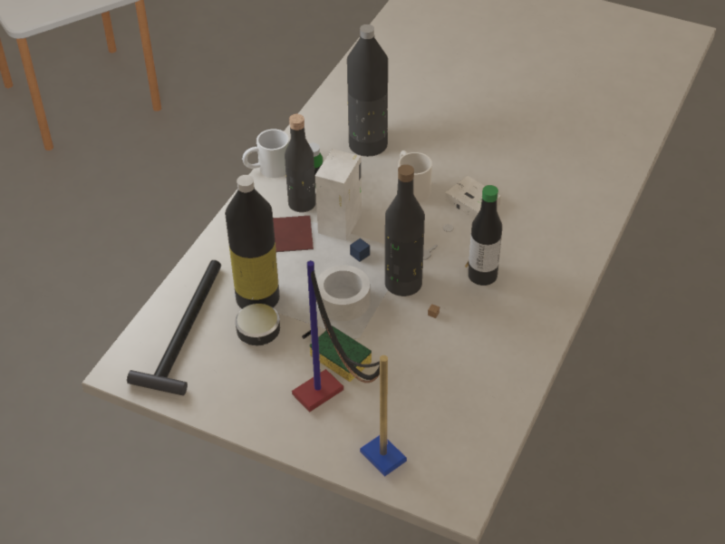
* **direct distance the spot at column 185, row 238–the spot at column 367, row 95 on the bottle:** 1.2 m.
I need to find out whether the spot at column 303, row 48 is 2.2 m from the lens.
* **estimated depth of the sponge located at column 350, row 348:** 2.3 m.
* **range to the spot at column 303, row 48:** 4.3 m.
